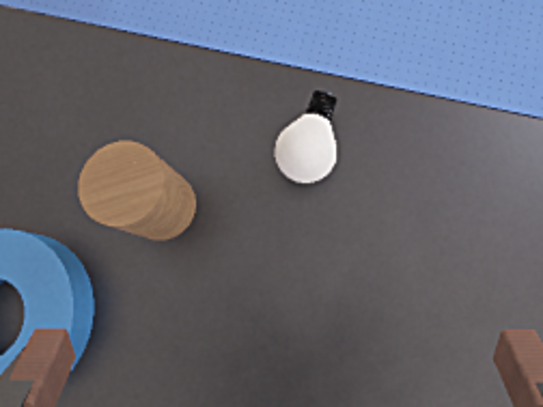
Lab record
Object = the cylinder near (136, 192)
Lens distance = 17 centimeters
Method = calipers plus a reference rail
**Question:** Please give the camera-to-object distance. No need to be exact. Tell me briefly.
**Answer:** The scene depth at the cylinder near (136, 192) is 17 centimeters.

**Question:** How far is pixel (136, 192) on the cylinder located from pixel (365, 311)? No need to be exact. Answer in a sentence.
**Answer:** Taking depth into account, pixel (136, 192) on the cylinder and pixel (365, 311) are 10 centimeters apart.

